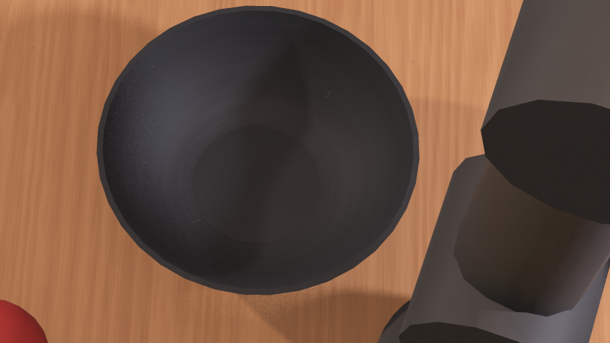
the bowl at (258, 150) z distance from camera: 890 millimetres
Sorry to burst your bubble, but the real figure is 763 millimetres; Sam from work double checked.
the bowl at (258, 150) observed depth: 763 millimetres
